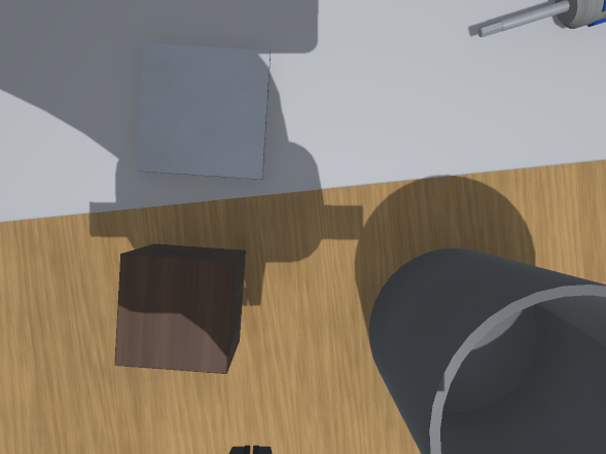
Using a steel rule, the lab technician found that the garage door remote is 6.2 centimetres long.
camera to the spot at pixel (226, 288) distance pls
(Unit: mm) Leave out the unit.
185

